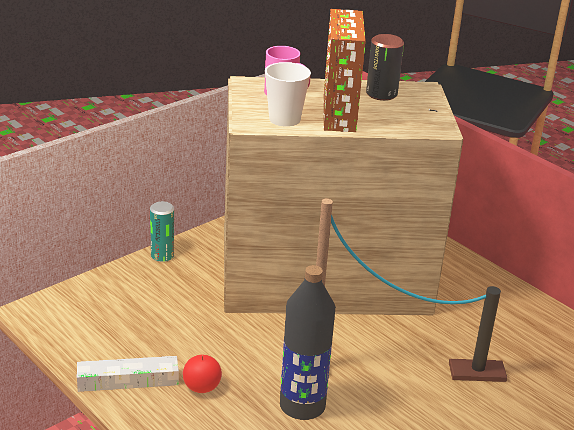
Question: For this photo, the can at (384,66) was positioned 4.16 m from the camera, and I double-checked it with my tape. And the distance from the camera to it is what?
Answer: 4.16 m.

